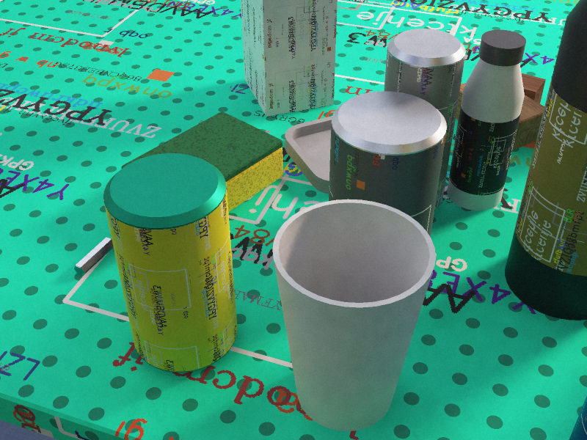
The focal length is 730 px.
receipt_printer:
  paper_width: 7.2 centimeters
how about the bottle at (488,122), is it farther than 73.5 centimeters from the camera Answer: nope
